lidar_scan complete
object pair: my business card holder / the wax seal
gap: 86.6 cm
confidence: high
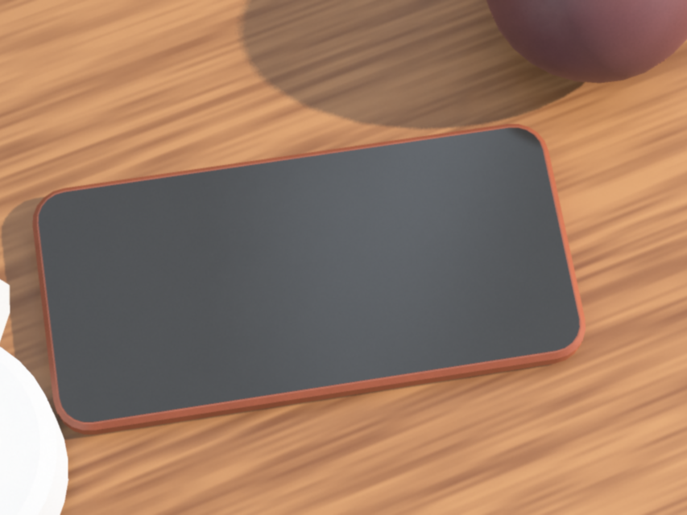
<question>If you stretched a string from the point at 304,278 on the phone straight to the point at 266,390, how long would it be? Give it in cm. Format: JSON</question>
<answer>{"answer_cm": 3.7}</answer>
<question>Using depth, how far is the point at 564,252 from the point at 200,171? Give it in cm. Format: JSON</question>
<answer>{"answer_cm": 11.3}</answer>
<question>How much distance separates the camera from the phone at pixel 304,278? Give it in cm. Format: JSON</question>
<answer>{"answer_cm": 58.8}</answer>
